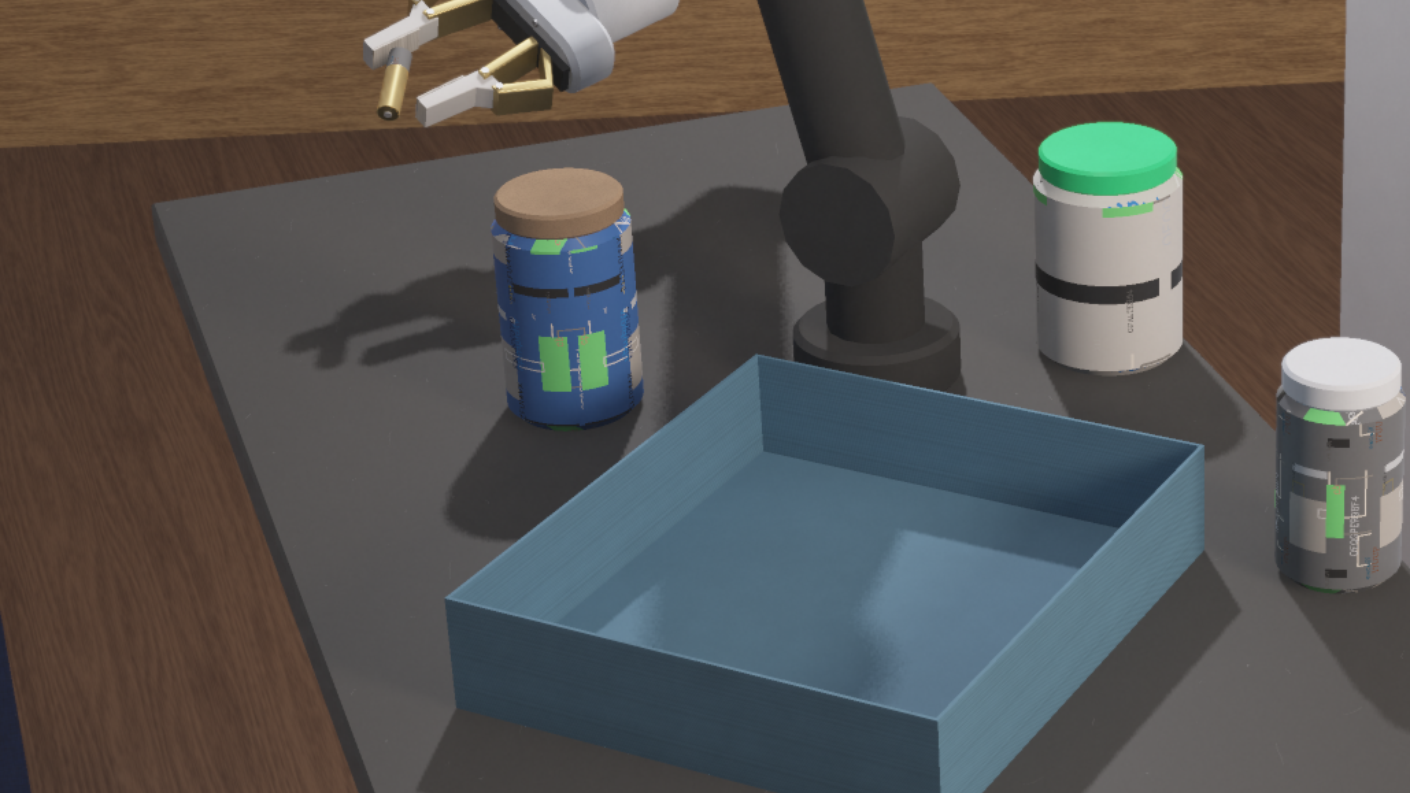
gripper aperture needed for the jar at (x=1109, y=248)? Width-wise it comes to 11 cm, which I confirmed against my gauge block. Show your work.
Real size ≈ 11.0 cm (given)
So the width is 11.0 cm.
